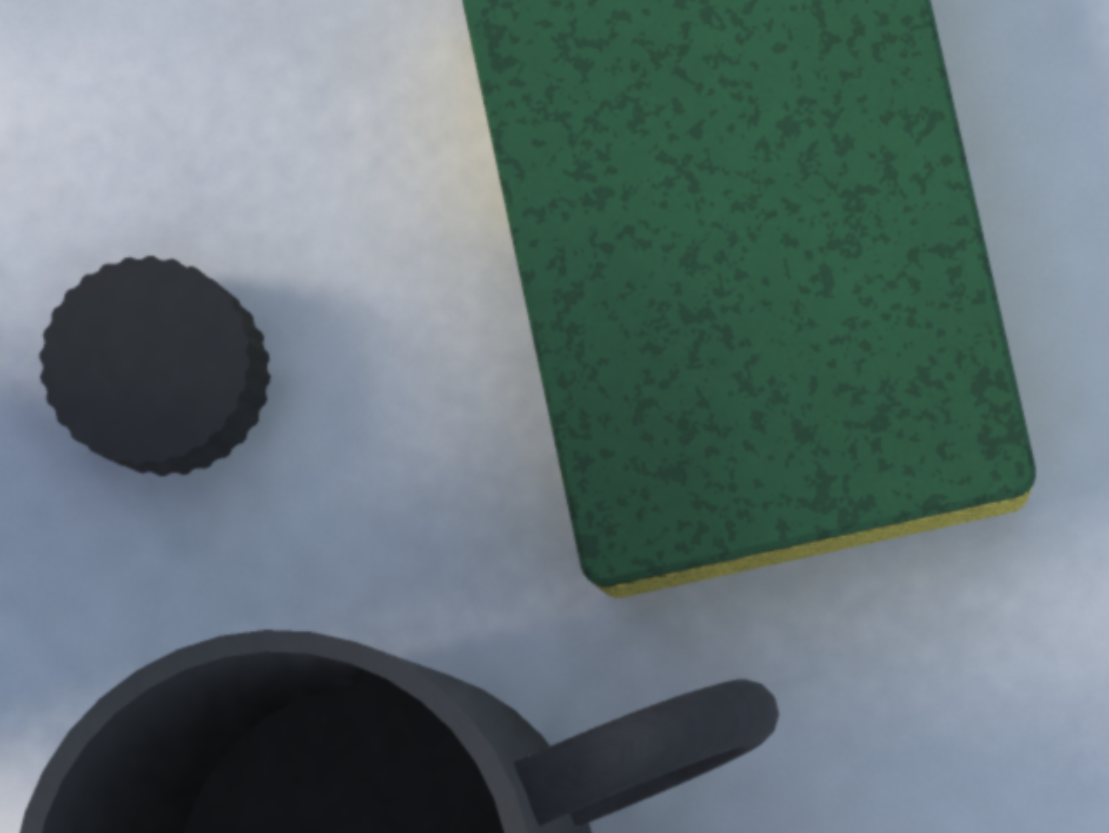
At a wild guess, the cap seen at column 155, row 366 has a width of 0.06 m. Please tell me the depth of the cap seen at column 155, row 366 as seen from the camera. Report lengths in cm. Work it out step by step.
True span: about 3.6 cm
Edges: (62, 302), (247, 432)
Span in pixels = sqrt((247 - 62)^2 + (432 - 302)^2) = 226 px
Focal length: about 3510 px
Distance = focal length * true span / span in pixels = 3510 * 3.6 / 226 = 55.9 cm
